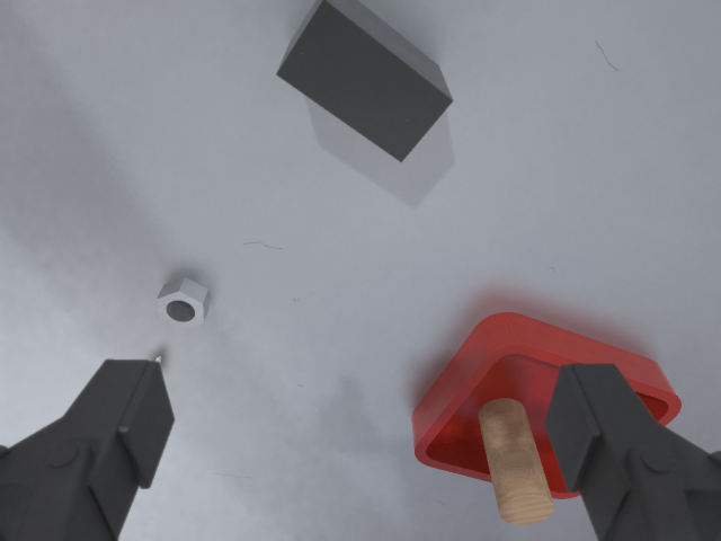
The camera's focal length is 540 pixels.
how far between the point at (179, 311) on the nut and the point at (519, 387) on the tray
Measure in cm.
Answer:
22.4 cm
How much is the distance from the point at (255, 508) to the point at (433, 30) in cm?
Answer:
39.6 cm
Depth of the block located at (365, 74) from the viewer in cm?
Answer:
19.8 cm
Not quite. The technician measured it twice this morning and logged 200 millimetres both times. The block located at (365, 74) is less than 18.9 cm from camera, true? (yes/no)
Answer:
No
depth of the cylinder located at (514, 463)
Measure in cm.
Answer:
33.1 cm
